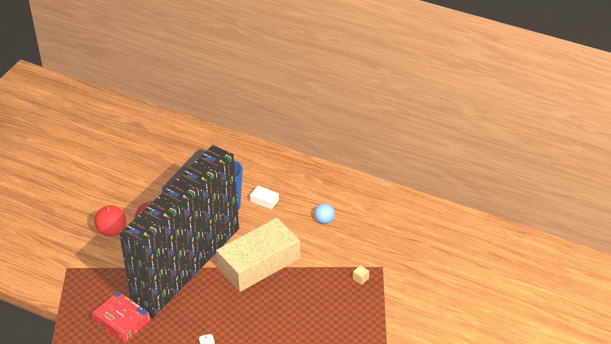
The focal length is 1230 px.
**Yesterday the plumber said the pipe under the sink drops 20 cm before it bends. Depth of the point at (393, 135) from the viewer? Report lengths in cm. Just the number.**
269

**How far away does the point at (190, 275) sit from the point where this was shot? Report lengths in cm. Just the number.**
246

